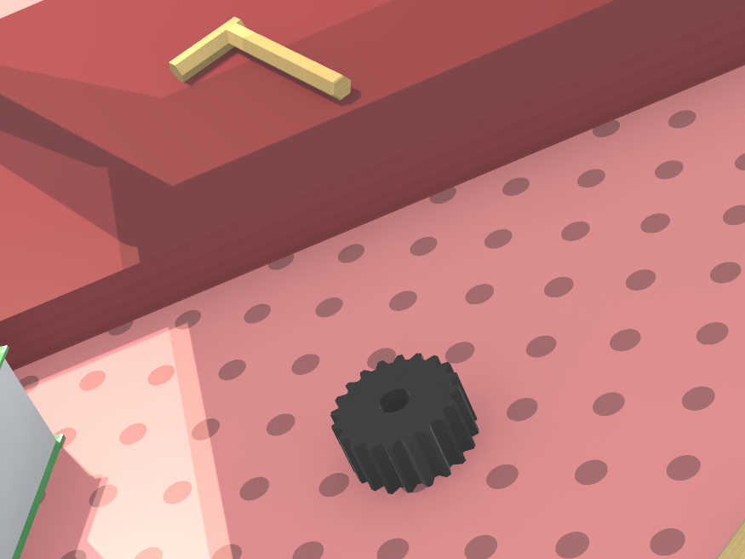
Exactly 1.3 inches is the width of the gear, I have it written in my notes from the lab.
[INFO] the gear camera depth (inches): 19
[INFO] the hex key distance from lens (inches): 24.6
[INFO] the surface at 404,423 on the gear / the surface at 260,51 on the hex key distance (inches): 7.3
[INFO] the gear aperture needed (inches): 1.3
